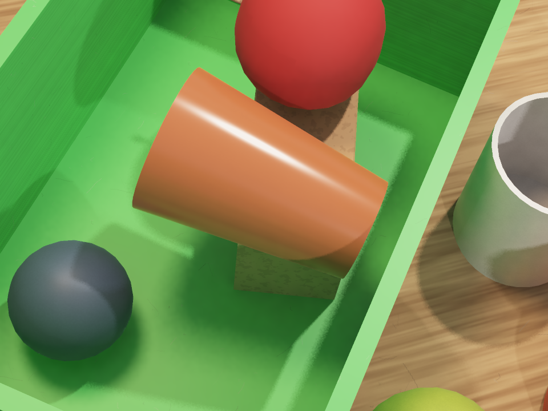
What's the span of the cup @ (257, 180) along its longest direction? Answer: Approx. 9.7 cm.
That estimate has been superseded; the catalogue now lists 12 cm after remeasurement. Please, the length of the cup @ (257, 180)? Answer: 12 cm.
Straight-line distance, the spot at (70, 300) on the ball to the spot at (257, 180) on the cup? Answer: Approx. 12.9 cm.
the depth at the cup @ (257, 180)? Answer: Approx. 52 cm.
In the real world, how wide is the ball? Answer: Approx. 6.8 cm.
